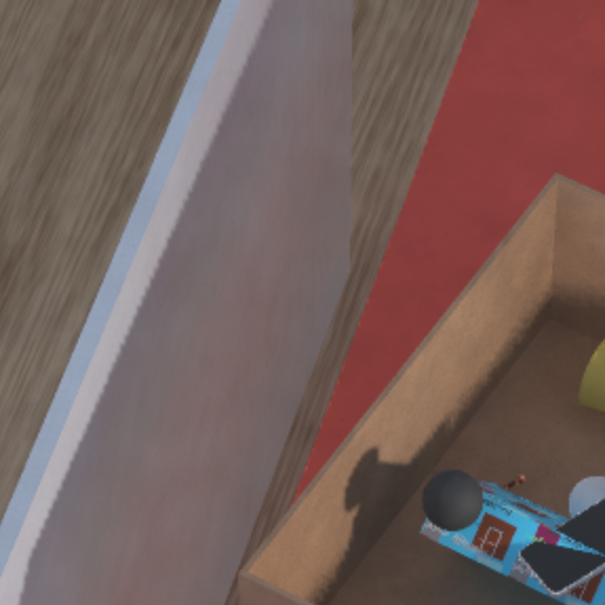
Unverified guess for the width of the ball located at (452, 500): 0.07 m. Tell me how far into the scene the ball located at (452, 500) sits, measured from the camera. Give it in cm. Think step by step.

True span ≈ 5.7 cm
Edges: (422, 500), (481, 500)
Span in pixels = 481 − 422 = 59 px
Focal length ≈ 4560 px
Depth = focal length × true span ÷ span in pixels = 4560 × 5.7 ÷ 59 = 440.5 cm
